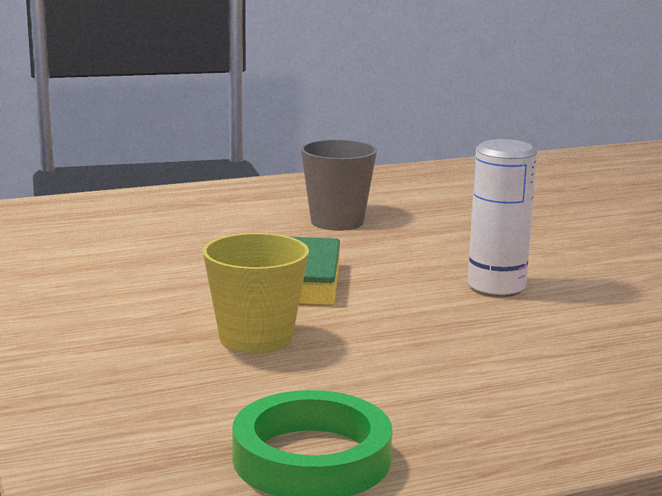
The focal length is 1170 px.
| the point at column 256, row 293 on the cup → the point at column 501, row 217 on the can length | 246 millimetres. |
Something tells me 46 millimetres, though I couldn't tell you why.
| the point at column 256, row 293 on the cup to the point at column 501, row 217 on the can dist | 246 millimetres. |
